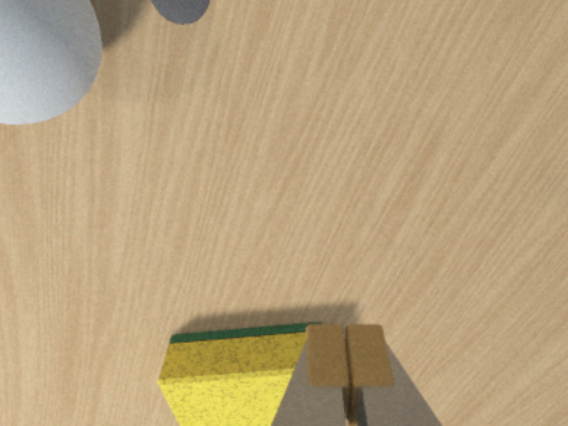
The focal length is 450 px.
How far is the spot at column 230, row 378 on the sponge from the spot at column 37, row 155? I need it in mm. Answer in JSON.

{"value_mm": 138}

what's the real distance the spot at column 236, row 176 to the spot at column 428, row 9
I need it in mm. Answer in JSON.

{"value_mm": 100}

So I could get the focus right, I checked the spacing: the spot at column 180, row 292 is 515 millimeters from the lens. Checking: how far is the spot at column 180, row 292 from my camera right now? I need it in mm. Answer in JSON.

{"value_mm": 515}

